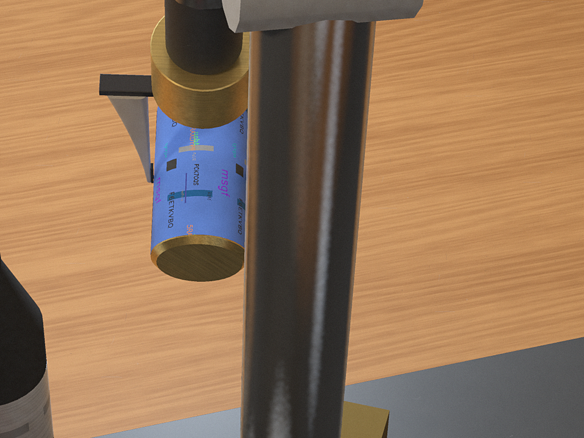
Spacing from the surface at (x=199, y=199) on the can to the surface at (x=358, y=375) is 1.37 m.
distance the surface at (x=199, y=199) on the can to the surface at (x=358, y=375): 1.37 m
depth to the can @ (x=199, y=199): 1.37 m
